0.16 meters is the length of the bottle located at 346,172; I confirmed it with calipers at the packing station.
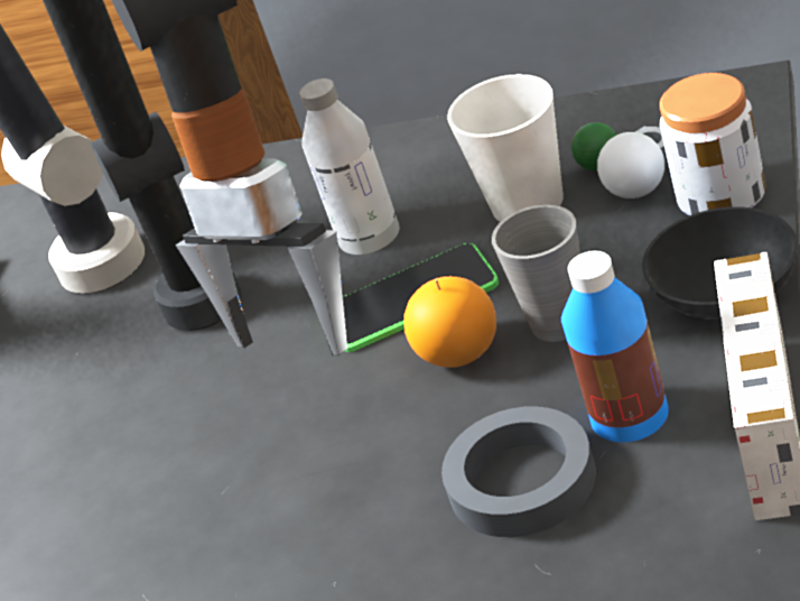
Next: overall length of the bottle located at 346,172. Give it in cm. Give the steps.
Real span = 16.0 cm (your figure)
There's nothing to calculate: the length is 16.0 cm.
